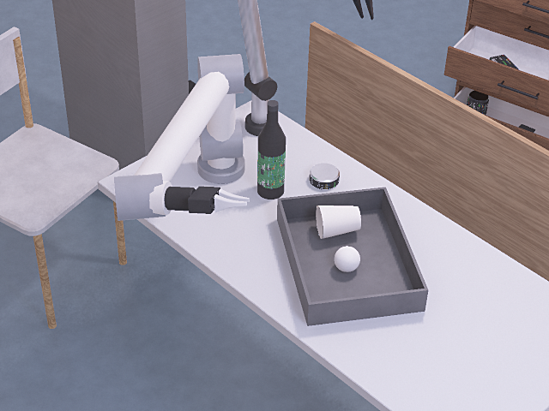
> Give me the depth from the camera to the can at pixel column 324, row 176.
305 cm
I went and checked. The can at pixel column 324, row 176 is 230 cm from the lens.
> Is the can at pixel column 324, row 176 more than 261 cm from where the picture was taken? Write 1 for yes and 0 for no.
0
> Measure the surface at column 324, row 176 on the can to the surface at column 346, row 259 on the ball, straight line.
27 cm
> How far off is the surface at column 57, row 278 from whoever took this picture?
294 cm
